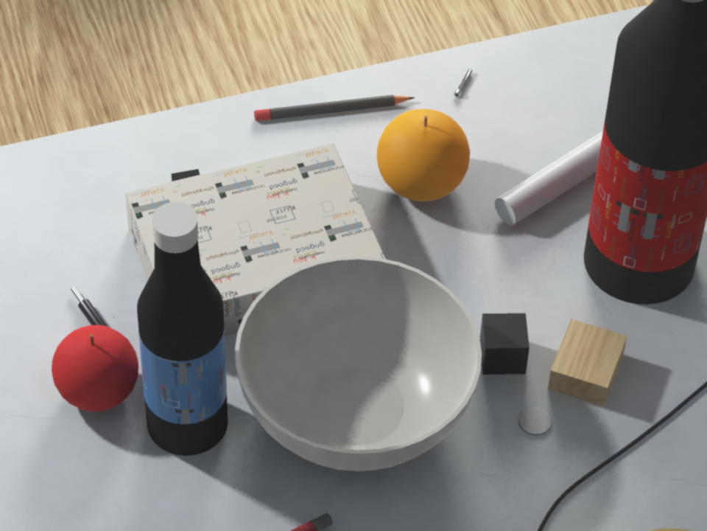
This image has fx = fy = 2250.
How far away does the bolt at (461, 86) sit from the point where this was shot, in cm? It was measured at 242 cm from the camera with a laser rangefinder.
242 cm.

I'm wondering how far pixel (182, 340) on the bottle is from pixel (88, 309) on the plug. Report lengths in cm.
26 cm.

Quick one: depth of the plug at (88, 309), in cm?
221 cm.

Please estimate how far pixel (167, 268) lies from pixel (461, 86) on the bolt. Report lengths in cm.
59 cm.

